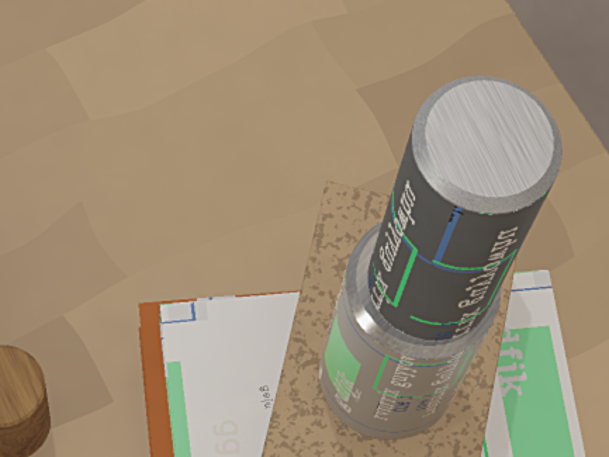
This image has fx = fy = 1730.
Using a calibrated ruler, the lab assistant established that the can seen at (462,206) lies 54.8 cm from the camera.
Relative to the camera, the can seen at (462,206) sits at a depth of 54.8 cm.
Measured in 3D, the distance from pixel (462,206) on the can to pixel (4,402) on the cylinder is 32.4 cm.
